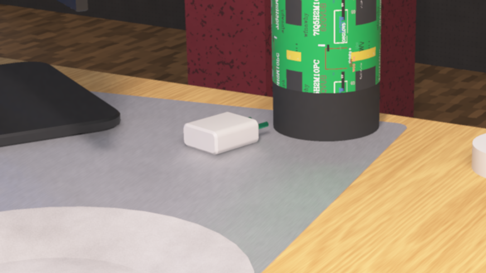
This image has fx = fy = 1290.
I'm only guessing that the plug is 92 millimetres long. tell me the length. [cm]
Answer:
5.8 cm.
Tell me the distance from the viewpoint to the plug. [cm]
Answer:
99.3 cm.
